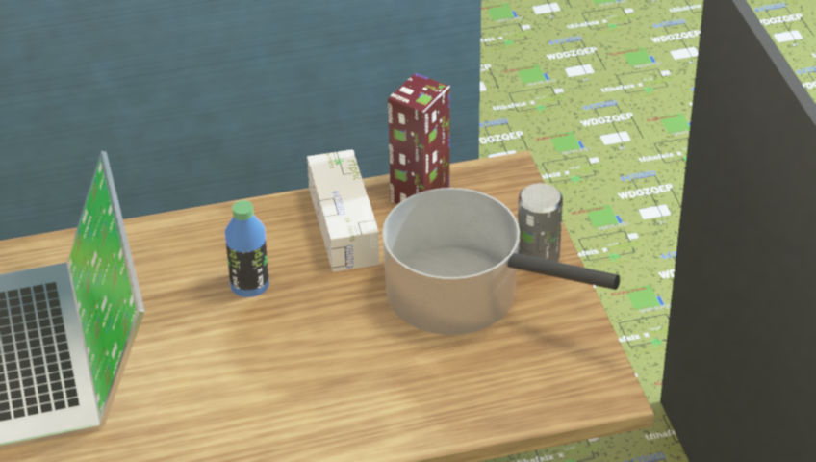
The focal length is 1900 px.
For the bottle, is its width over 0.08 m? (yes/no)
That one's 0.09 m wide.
yes
